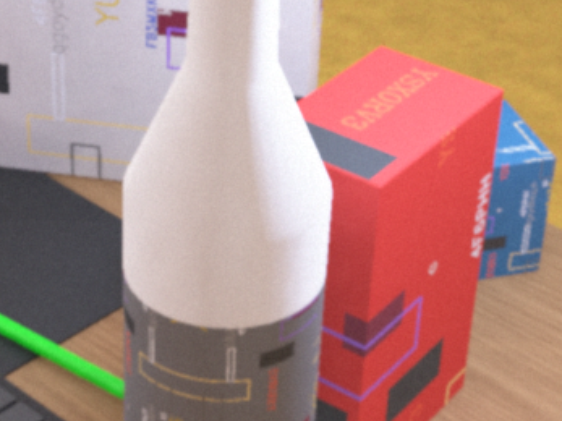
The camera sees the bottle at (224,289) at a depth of 55.5 centimeters.
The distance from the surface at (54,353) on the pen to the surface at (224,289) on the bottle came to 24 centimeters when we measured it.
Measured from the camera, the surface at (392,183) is 63.4 centimeters away.
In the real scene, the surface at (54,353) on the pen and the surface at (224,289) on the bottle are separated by 24 centimeters, point to point.
